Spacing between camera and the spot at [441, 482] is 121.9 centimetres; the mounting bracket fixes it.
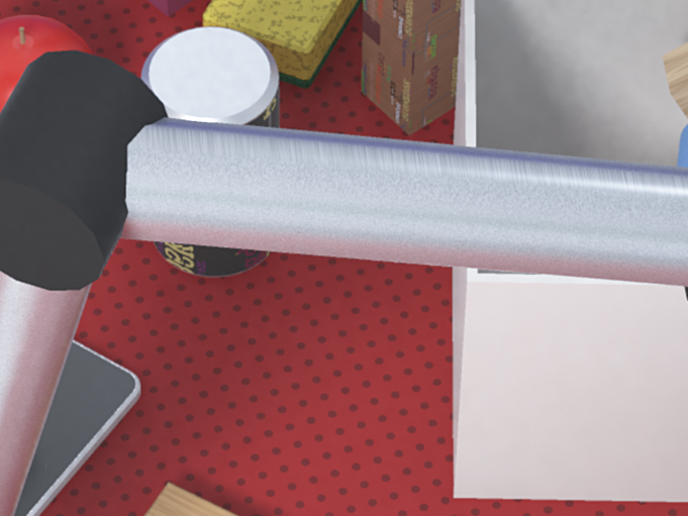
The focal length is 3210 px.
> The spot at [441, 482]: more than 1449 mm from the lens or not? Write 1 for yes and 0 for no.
0
